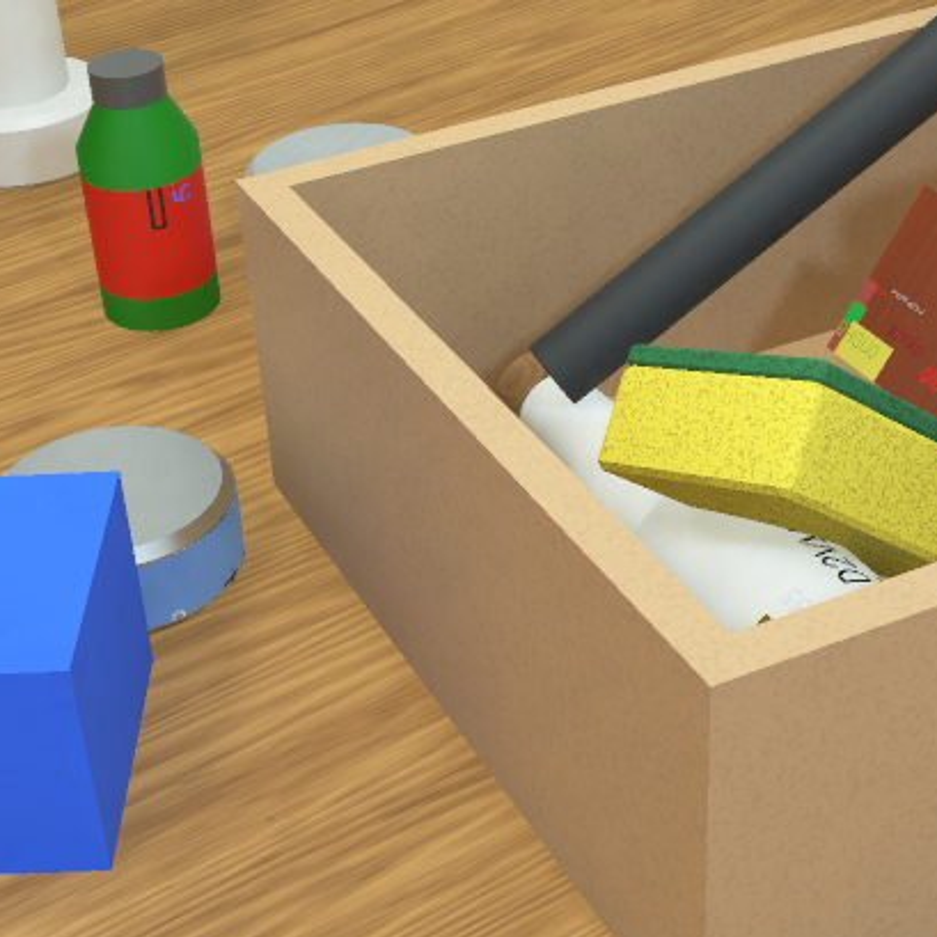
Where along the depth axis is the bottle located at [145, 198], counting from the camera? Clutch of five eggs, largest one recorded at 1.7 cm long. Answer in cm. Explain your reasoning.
Physical size ≈ 11.1 cm
Endpoints: (122, 52), (168, 327)
Size in pixels = √((168 - 122)² + (327 - 52)²) = 279 px
Focal length ≈ 2020 px
Distance = focal length · physical size / size in pixels = 2020 · 11.1 / 279 = 80.4 cm
